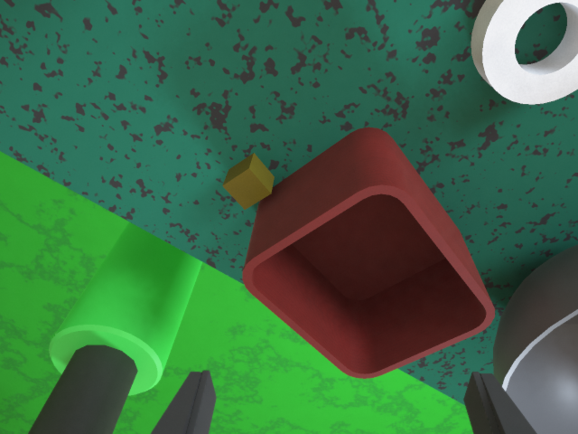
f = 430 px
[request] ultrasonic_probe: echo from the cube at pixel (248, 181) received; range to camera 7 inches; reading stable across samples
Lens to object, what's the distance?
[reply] 7 inches.
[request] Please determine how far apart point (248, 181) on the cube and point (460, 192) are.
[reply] ~4 inches.
